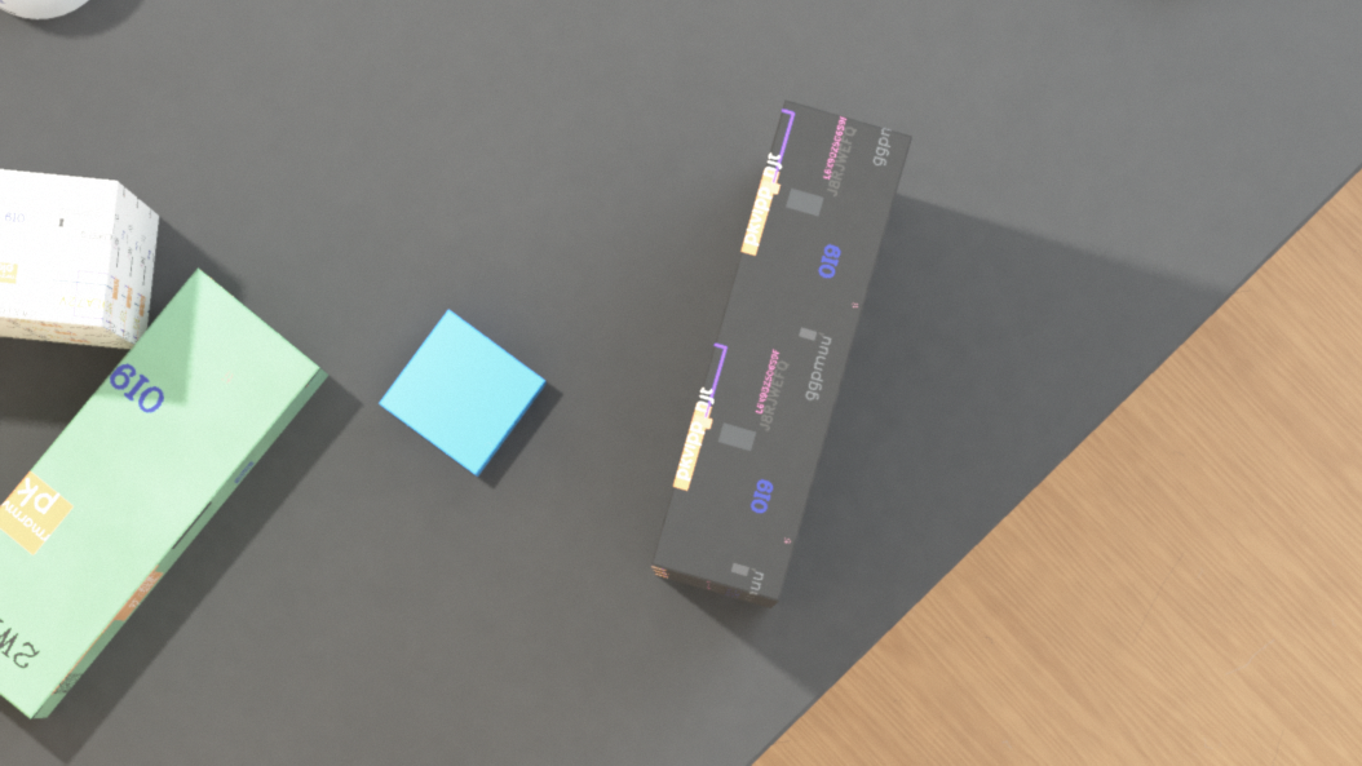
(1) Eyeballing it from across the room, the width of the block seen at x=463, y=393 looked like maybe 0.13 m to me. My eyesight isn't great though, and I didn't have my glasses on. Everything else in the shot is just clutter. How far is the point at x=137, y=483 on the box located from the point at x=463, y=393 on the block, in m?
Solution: roughly 0.15 m
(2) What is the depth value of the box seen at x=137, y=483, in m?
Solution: roughly 2.72 m
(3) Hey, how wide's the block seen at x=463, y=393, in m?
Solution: roughly 0.05 m
